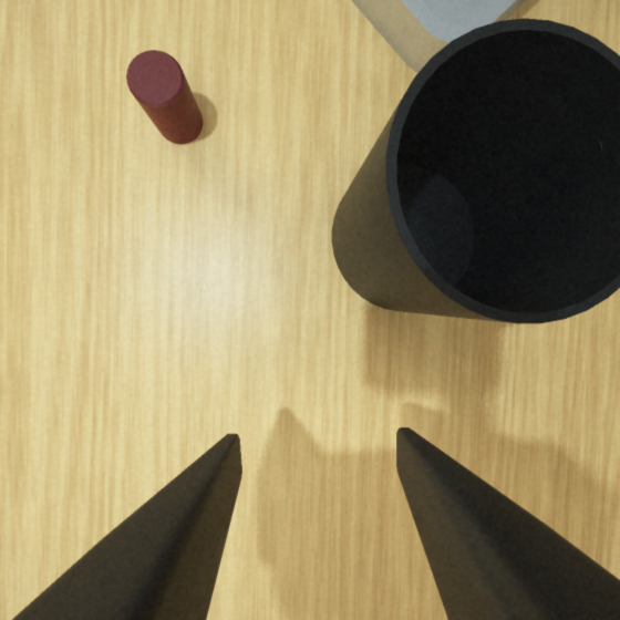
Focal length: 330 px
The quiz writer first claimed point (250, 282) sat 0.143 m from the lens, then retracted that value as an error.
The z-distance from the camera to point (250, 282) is 0.181 m.
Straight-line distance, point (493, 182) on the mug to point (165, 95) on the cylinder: 0.152 m.
